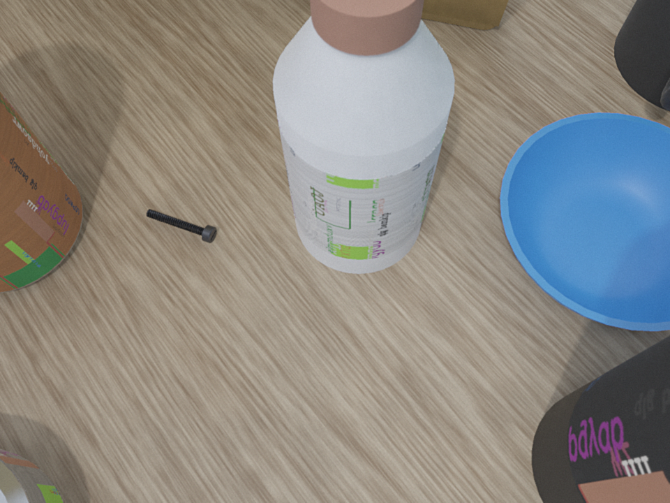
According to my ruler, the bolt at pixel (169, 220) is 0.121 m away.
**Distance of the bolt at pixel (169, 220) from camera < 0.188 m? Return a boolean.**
true

